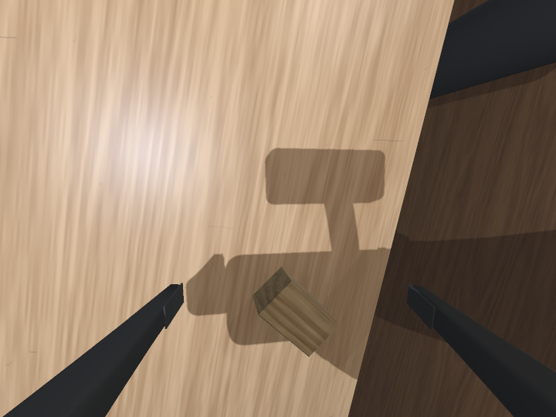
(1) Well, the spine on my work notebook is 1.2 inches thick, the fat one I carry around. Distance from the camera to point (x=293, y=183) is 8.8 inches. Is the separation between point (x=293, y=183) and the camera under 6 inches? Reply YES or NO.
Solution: NO
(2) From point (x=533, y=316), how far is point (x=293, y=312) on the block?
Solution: 16.4 inches
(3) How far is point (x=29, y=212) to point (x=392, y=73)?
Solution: 12 inches
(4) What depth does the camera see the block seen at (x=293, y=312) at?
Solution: 8.2 inches
